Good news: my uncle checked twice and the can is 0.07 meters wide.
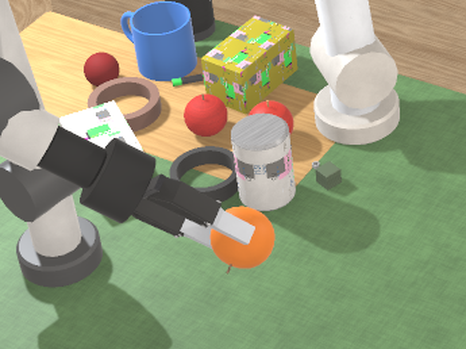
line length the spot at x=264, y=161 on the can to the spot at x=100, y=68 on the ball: 0.38 meters.
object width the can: 0.07 meters.
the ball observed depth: 2.09 meters.
